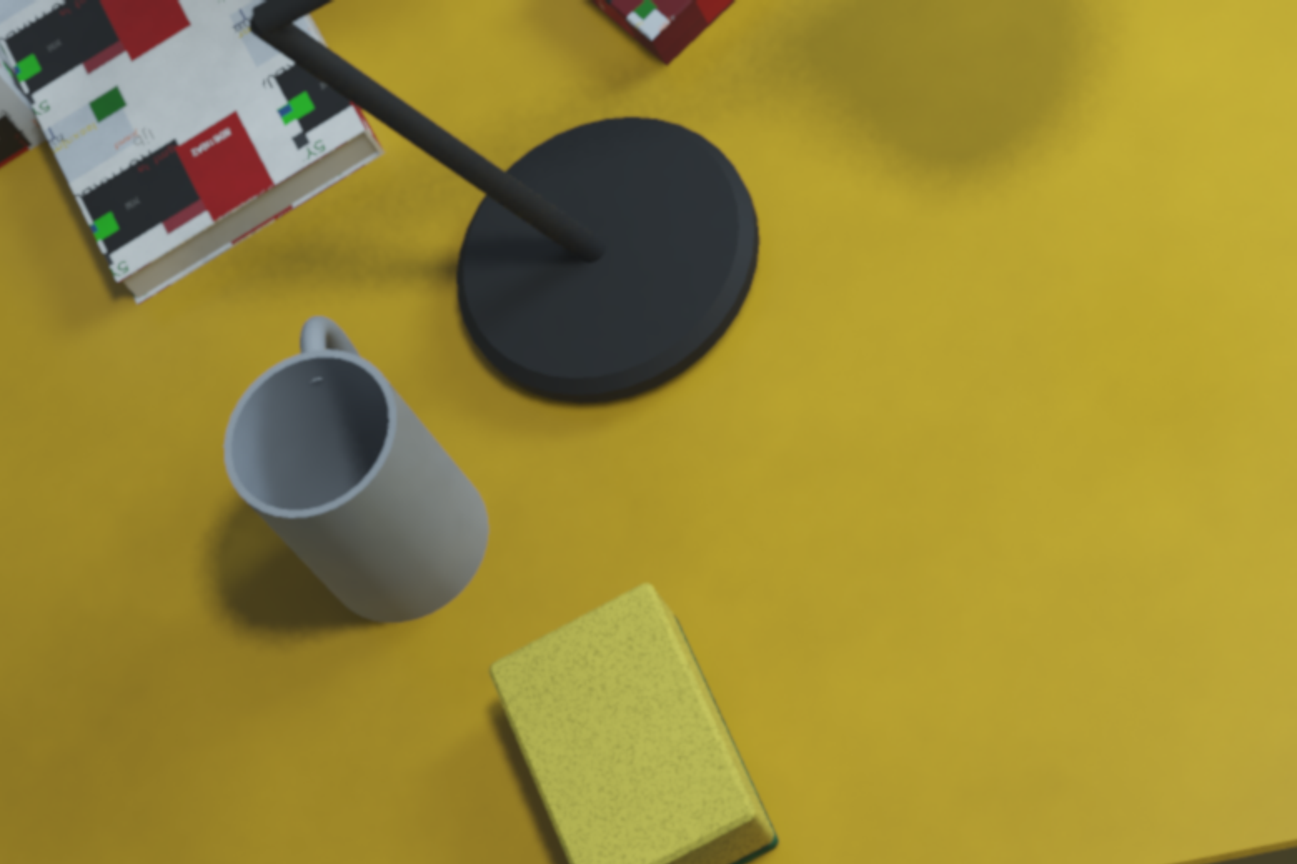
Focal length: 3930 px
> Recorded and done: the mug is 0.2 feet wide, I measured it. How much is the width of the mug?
0.2 feet
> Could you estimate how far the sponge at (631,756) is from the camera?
4.3 feet
